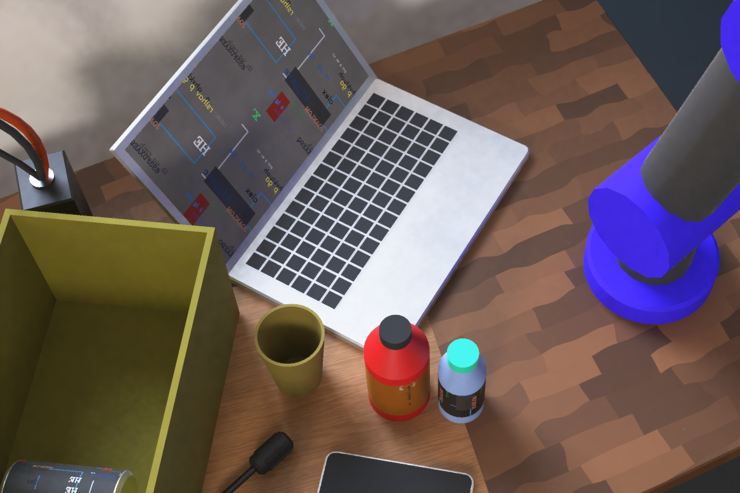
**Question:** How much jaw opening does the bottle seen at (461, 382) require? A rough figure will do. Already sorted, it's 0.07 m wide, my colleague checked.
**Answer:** 0.07 m

